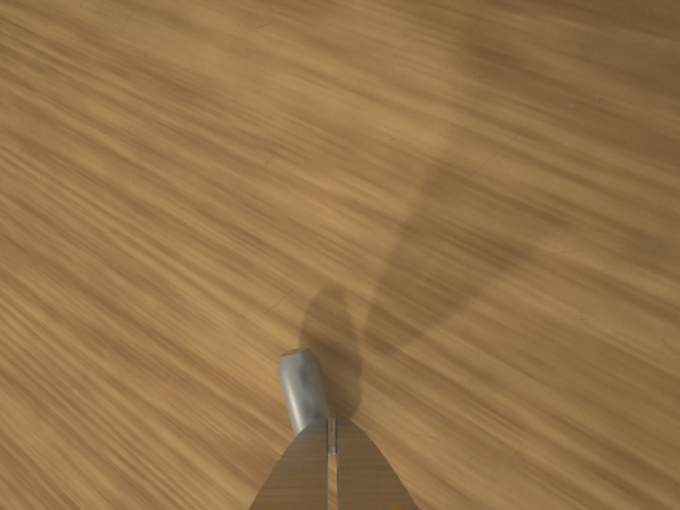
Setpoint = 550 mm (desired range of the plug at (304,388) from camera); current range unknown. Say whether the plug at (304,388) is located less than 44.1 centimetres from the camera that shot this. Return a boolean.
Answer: True
